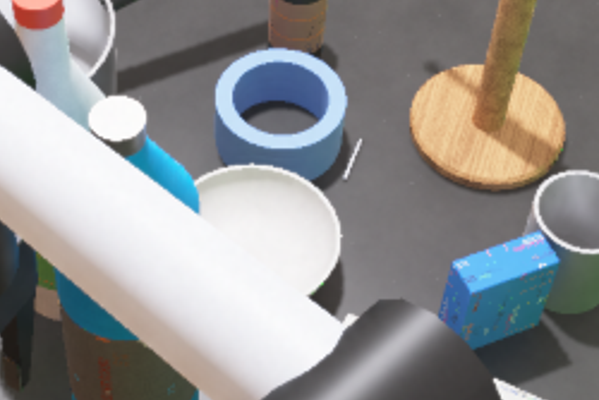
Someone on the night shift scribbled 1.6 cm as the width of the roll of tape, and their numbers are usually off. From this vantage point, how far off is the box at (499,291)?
That's 99.7 cm.
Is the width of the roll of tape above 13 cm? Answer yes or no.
No.
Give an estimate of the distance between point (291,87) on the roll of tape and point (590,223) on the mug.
Estimated: 26.3 cm.
